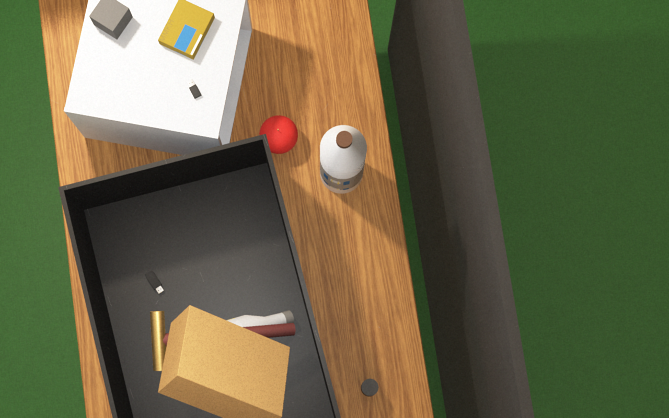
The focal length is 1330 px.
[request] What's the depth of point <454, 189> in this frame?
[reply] 266 centimetres.
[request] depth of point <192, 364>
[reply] 235 centimetres.
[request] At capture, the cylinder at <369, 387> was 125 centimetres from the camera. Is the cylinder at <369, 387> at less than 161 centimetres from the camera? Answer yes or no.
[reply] Yes.
